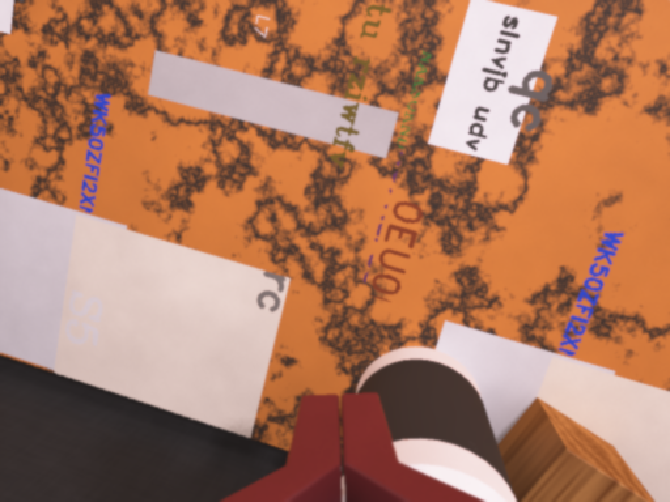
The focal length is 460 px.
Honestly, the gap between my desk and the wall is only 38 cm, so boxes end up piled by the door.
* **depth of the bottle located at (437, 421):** 16.3 cm
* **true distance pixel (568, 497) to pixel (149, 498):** 18.6 cm
